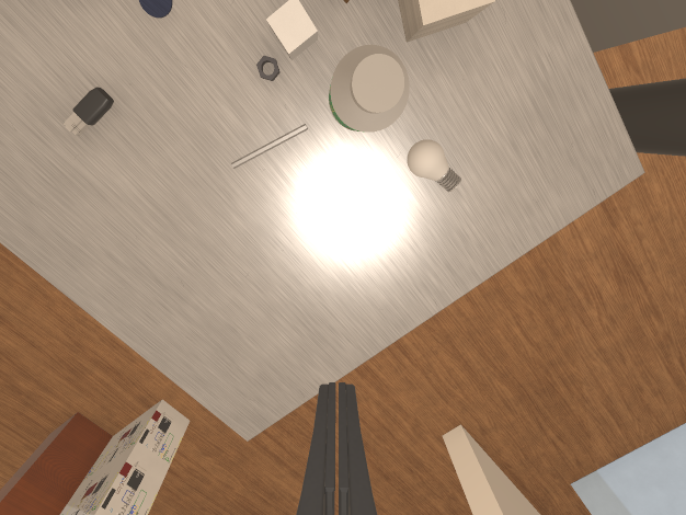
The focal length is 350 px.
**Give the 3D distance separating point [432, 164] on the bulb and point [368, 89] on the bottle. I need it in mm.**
114 mm

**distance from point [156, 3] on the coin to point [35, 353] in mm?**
1405 mm

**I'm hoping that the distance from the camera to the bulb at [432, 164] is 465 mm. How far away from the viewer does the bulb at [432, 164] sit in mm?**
291 mm

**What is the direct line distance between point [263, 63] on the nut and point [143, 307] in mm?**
264 mm

